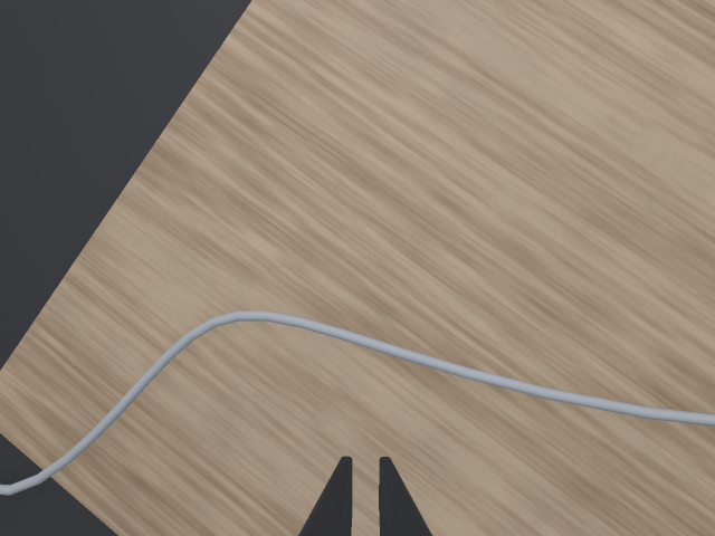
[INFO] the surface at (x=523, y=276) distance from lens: 20cm
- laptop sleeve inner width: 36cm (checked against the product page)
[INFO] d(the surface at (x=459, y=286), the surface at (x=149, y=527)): 17cm
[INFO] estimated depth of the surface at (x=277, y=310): 21cm
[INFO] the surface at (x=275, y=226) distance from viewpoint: 21cm
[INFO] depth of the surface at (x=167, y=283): 21cm
